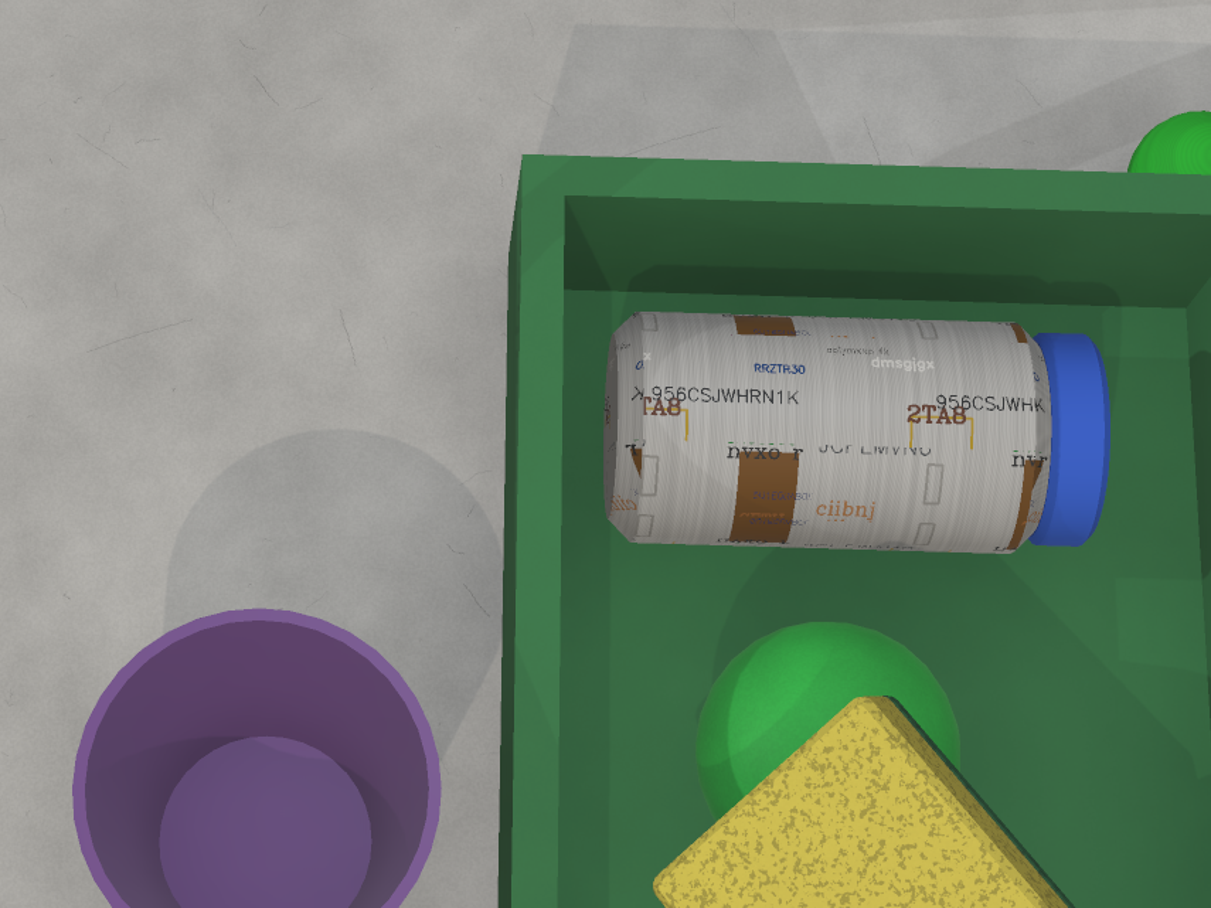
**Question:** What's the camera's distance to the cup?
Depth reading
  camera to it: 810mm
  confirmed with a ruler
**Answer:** 810mm

